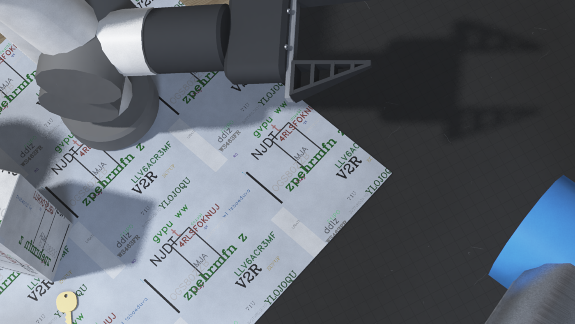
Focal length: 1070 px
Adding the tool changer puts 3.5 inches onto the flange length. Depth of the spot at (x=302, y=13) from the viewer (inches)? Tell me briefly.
About 47.5 inches.
